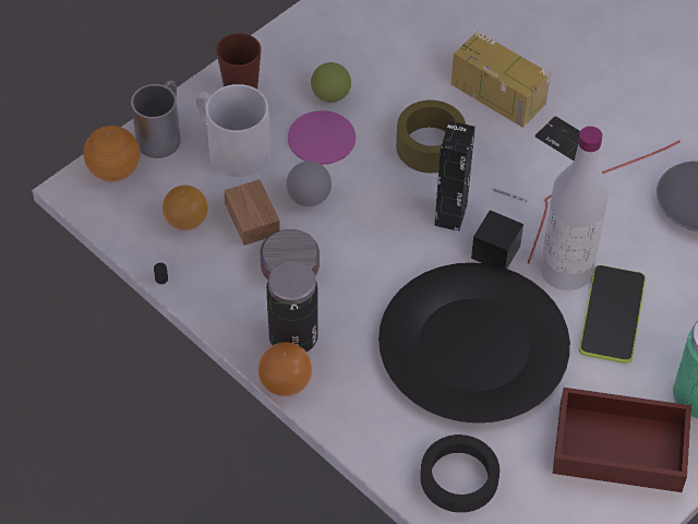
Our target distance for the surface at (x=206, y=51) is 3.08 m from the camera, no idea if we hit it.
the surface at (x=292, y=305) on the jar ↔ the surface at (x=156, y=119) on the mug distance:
0.41 m
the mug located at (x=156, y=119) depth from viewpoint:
2.64 m
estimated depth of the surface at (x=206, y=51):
3.73 m
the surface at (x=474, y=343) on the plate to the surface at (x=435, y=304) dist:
0.08 m
